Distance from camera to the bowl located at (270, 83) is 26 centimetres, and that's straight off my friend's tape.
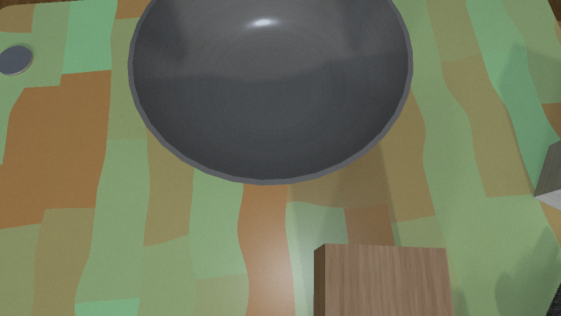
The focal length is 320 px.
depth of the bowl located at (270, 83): 26 centimetres
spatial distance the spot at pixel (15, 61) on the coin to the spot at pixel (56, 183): 12 centimetres
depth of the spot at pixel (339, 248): 16 centimetres
